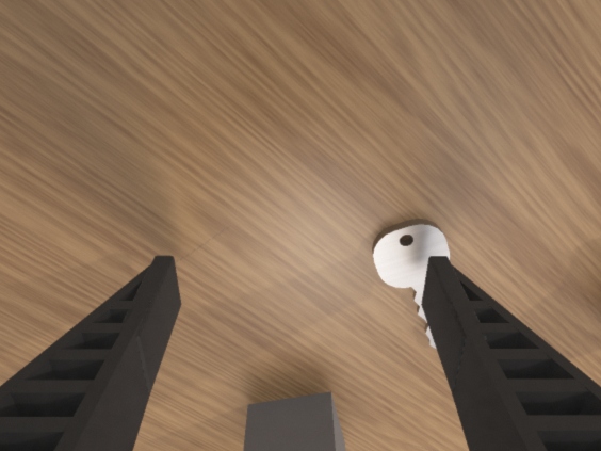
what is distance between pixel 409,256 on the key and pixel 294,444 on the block 7.3cm
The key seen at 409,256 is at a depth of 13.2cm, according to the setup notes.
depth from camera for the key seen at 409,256 13.2cm
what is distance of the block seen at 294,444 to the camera 15.2cm
